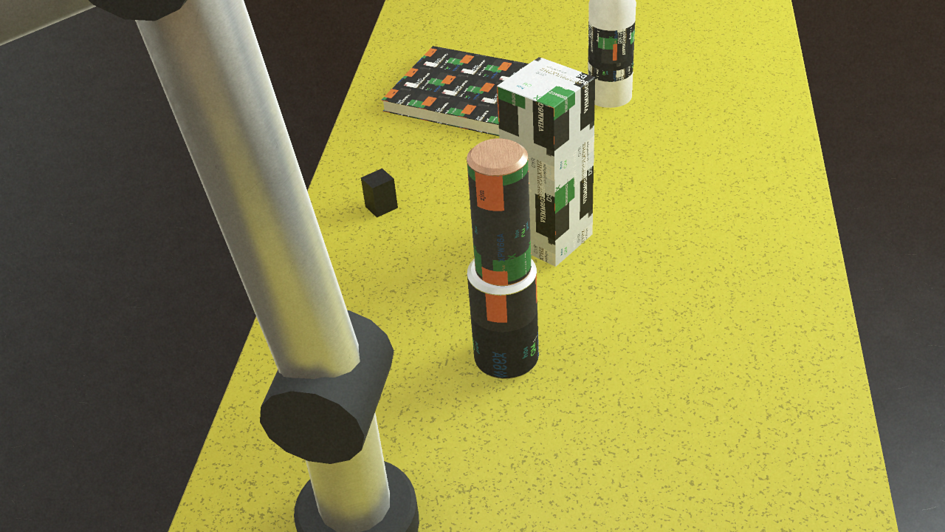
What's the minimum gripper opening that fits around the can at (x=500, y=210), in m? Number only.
0.051

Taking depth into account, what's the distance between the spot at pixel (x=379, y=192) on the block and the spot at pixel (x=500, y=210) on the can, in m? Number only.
0.362

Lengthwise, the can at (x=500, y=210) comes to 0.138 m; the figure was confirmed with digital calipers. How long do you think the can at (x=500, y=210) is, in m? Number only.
0.138

